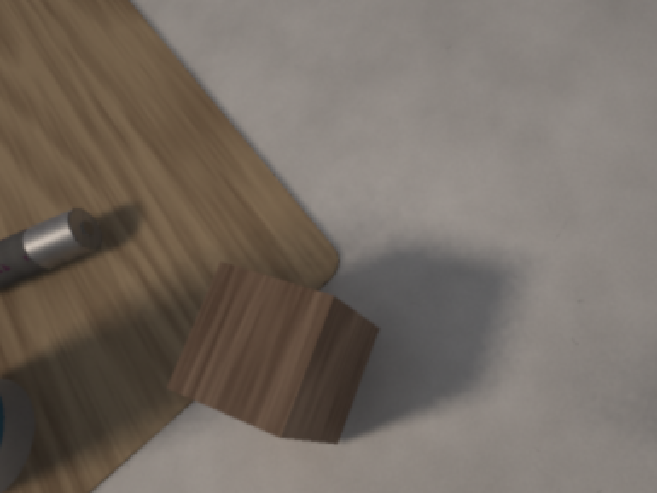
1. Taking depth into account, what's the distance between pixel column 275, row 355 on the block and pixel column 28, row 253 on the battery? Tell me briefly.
15.7 cm
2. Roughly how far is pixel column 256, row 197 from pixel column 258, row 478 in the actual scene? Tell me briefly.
Just about 11.7 cm.
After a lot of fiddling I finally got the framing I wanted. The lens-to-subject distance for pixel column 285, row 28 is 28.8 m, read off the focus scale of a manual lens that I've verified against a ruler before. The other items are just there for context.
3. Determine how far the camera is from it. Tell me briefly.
That 28.8 m doesn't fit this picture. I'd estimate 28.8 cm.
